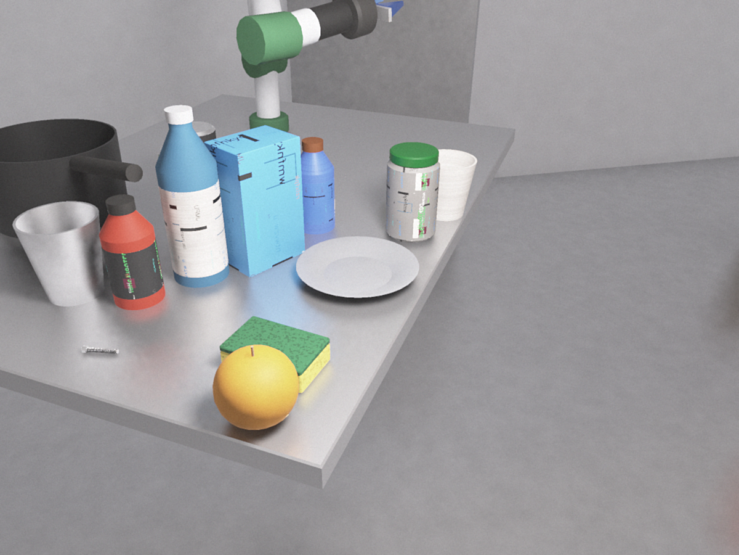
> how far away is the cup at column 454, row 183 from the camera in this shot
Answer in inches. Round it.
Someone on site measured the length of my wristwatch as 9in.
36
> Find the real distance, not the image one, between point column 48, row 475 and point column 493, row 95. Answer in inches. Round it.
105
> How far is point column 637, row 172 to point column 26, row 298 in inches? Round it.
140
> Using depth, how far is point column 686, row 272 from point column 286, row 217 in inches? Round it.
92
